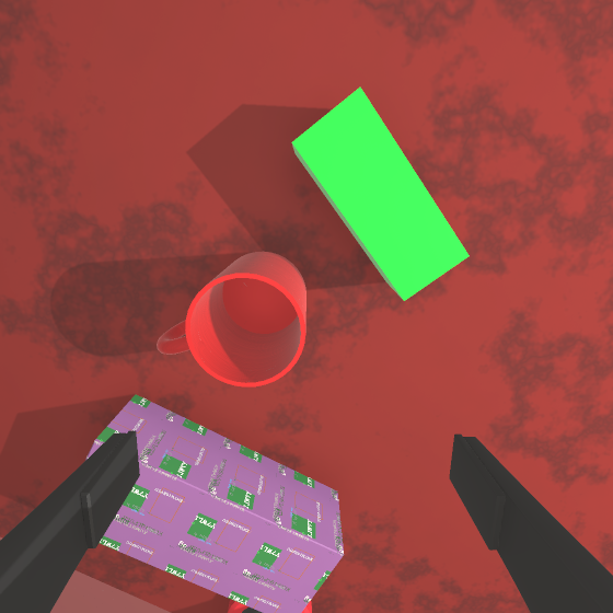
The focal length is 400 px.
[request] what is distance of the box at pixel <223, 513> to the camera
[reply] about 31 cm
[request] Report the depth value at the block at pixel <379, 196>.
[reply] about 25.6 cm
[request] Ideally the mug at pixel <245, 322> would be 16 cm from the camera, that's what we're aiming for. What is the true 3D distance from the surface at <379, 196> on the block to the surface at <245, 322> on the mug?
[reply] about 15.7 cm
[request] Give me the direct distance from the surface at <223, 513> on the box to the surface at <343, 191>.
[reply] about 25.9 cm
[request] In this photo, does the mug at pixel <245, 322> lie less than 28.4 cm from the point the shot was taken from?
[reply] nope
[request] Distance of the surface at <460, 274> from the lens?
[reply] about 33.4 cm
